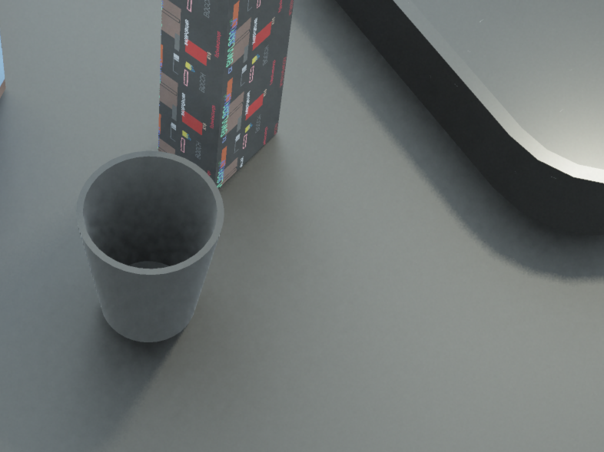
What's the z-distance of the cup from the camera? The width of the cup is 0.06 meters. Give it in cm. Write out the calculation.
Physical size = 6.0 cm, as given
Edge pixels: (76, 221), (209, 265)
Apparent size = √((209 − 76)² + (265 − 221)²) = 140 px
Focal length ≈ 1730 px
Distance = focal length × physical size ÷ apparent size = 1730 × 6.0 ÷ 140 = 74.1 cm
